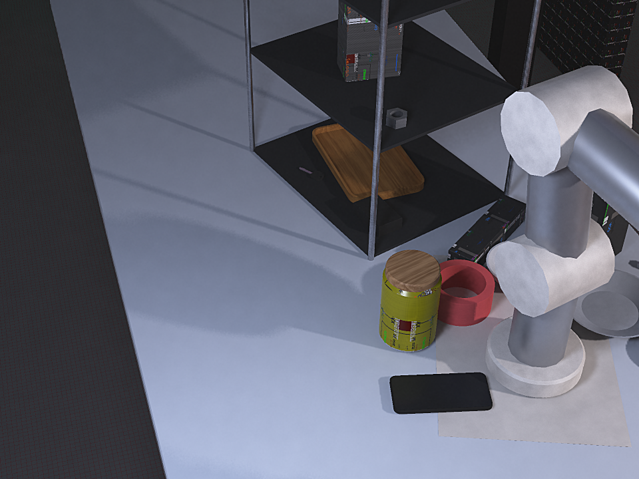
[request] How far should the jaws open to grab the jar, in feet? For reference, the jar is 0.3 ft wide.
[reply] 0.3 ft
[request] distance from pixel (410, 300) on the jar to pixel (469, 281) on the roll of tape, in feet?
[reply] 0.7 ft
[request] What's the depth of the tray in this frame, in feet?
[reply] 6.7 ft
